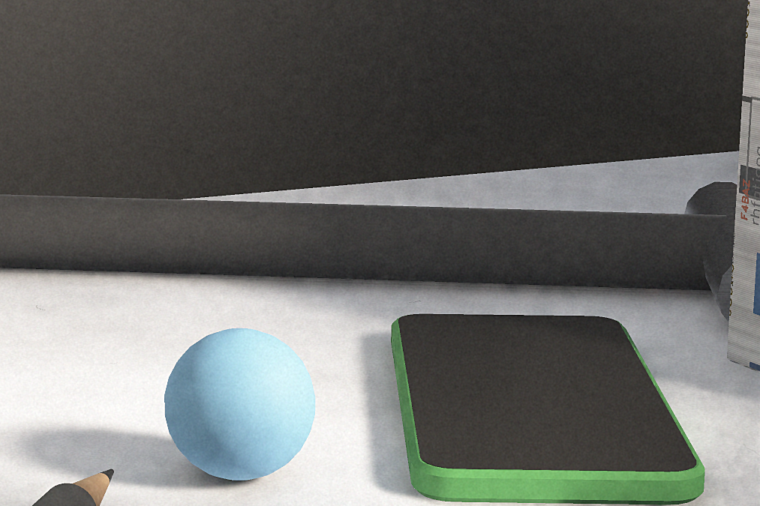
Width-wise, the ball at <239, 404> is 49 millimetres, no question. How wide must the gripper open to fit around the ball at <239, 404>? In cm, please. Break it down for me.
Actual size = 4.9 cm (your figure)
No estimate is needed, so the answer is 4.9 cm.
